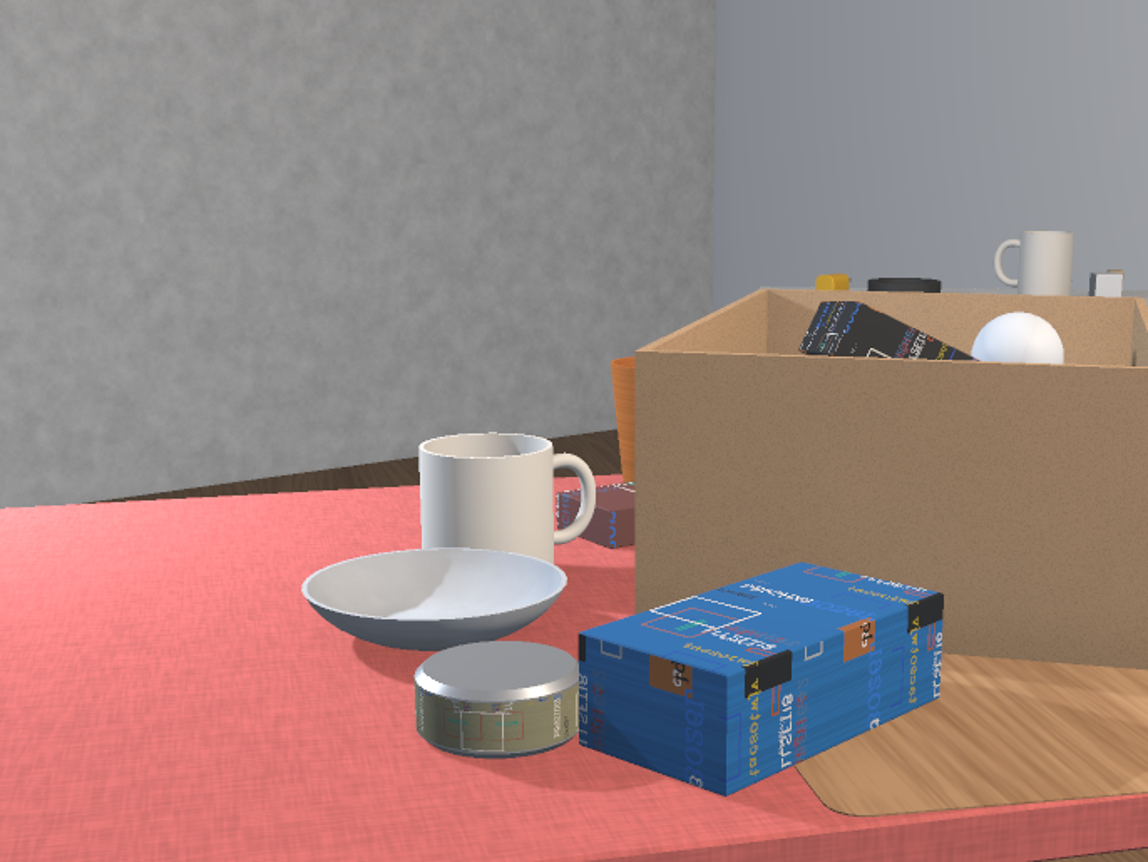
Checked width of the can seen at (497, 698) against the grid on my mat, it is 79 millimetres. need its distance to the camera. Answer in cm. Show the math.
Real span = 7.9 cm (your figure)
Edge pixels: (415, 699), (578, 699)
Span in pixels = 578 − 415 = 163 px
Focal length ≈ 1600 px
Depth = focal length × real span ÷ span in pixels = 1600 × 7.9 ÷ 163 = 77.5 cm
